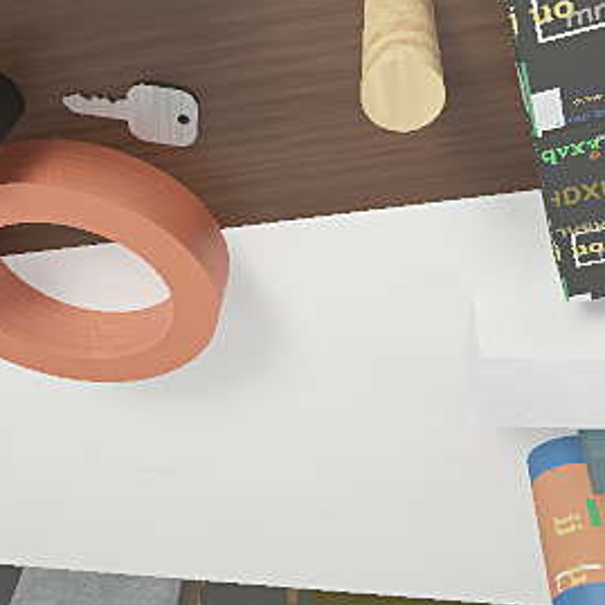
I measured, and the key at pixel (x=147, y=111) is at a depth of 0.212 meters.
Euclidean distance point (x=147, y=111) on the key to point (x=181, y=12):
0.037 meters.
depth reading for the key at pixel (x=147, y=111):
0.212 meters.
